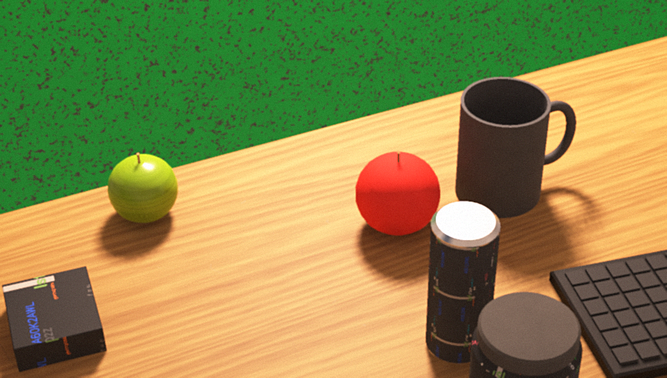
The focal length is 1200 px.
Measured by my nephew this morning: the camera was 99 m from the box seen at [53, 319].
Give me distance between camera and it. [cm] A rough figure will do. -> Roughly 99 centimetres. The 99 m figure must have the wrong number or unit.
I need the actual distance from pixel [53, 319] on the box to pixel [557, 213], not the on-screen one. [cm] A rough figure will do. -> Roughly 47 centimetres.
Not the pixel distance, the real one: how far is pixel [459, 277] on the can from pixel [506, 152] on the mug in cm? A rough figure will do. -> Roughly 20 centimetres.
